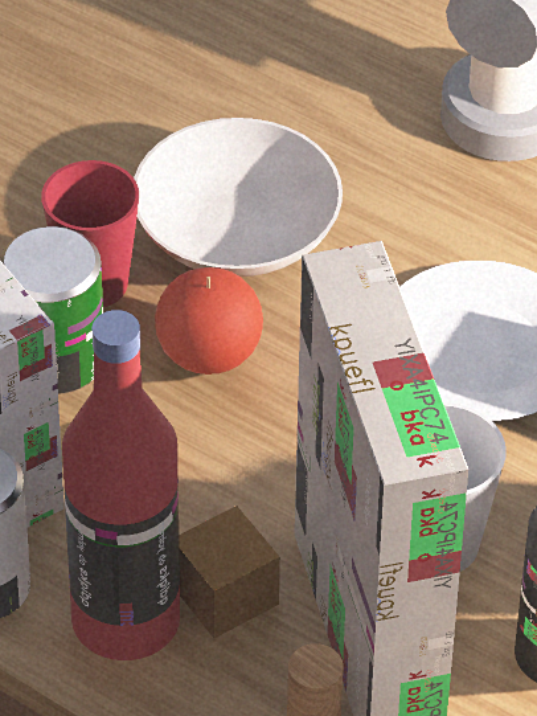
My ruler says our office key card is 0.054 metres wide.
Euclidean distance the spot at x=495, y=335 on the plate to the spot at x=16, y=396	0.4 metres
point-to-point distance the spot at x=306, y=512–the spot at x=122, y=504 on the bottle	0.2 metres
